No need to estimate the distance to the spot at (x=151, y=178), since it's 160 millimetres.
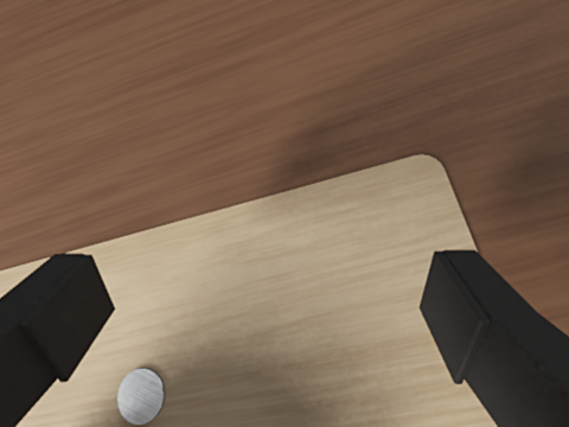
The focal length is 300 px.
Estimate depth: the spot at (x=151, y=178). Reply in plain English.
Based on your figure, 160 millimetres.

